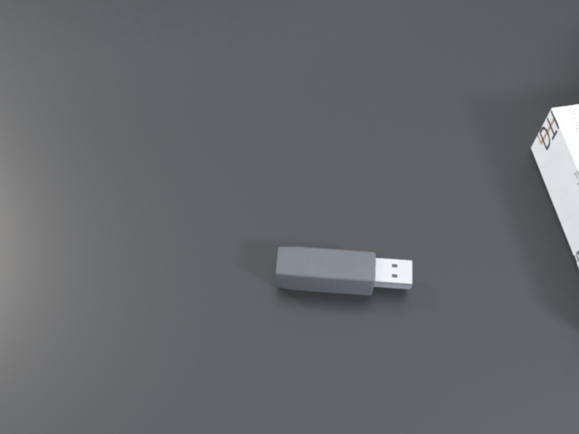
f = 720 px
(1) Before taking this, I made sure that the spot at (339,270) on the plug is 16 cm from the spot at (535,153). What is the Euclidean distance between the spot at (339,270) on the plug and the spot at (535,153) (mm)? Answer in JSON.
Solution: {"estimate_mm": 160}
